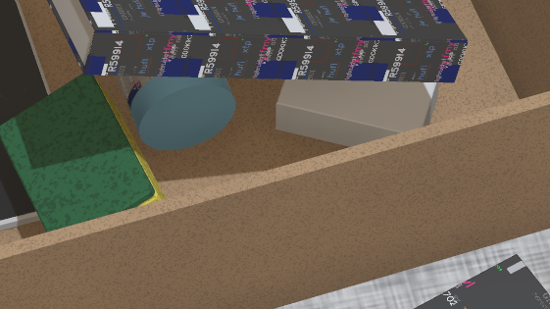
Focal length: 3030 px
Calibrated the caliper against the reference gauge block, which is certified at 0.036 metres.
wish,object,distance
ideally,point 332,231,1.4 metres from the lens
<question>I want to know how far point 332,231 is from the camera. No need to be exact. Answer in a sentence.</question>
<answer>In camera coordinates, point 332,231 has a depth of 1.6 metres.</answer>
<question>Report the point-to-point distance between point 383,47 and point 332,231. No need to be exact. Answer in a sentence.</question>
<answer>In the real scene, point 383,47 and point 332,231 are separated by 0.1 metres, point to point.</answer>
